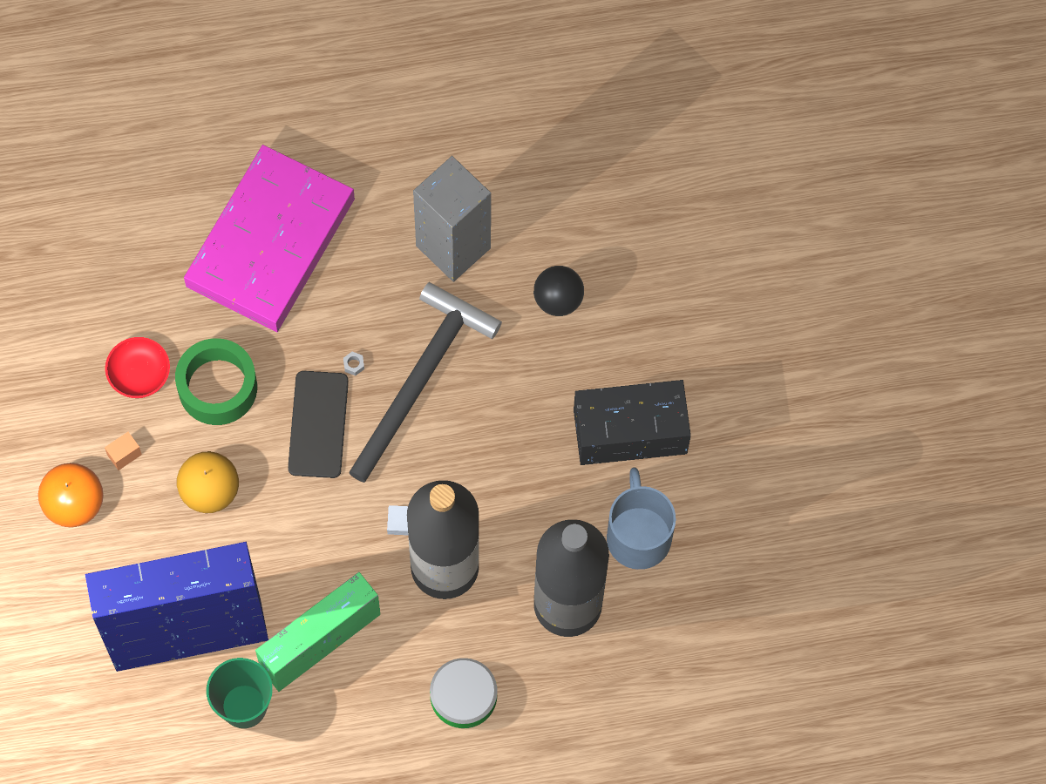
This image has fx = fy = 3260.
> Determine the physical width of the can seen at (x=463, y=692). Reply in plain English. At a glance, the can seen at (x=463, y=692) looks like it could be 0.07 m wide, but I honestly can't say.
Around 0.08 m, I'd say.
